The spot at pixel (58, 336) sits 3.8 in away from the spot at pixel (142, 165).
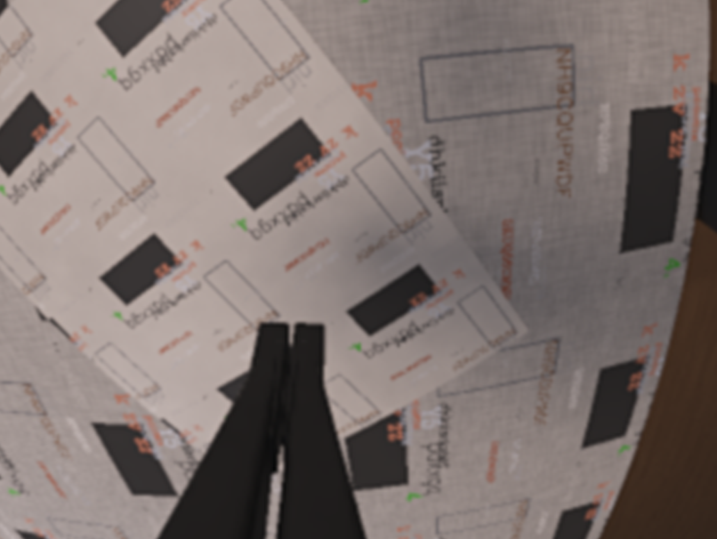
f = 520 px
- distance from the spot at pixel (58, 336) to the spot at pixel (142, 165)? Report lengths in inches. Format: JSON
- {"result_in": 3.8}
